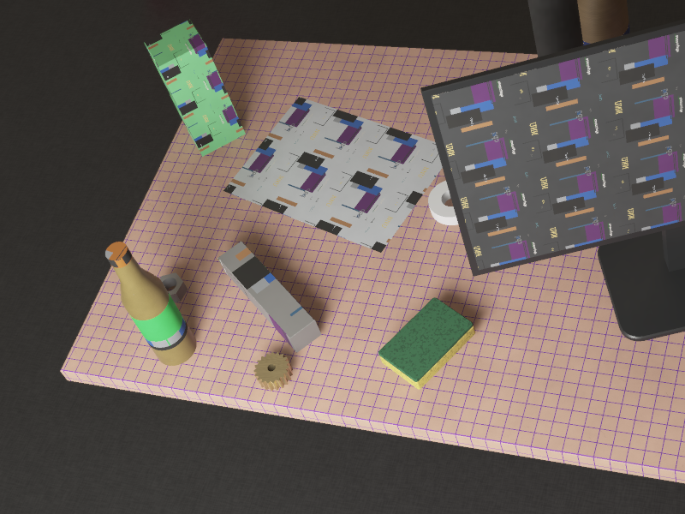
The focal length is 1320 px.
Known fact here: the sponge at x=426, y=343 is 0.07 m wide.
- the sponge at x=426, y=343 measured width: 0.07 m
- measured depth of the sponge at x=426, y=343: 1.58 m
